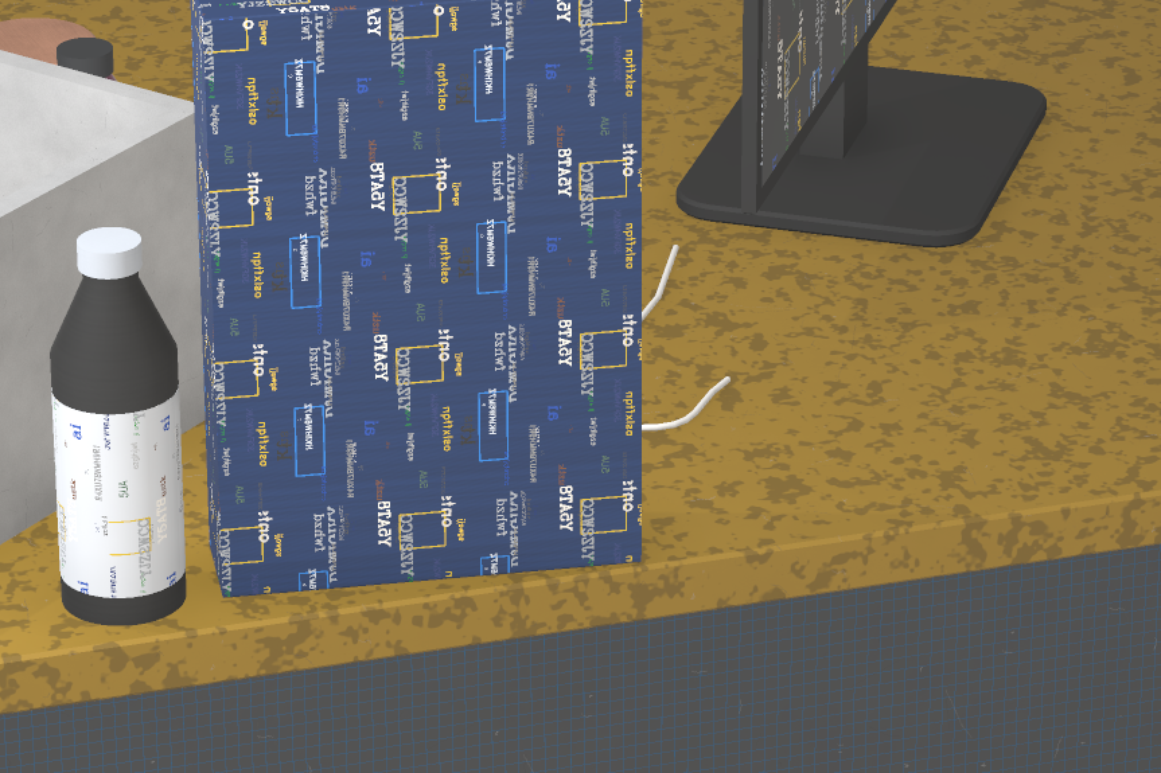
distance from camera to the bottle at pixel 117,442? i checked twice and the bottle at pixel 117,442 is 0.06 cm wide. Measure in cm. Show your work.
0.06 cm can't be right, so I'll go by the picture.
True size ≈ 5.8 cm
Edge pixels: (54, 429), (179, 423)
Apparent size = √((179 − 54)² + (429 − 423)²) = 125 px
Focal length ≈ 5360 px
Depth = focal length × true size / apparent size = 5360 × 5.8 / 125 = 248.7 cm
